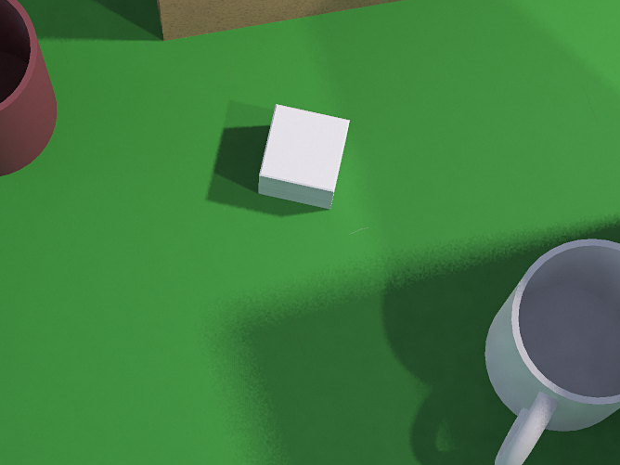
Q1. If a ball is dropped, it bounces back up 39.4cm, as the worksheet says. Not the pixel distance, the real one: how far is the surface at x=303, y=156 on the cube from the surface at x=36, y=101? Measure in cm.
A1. 13cm

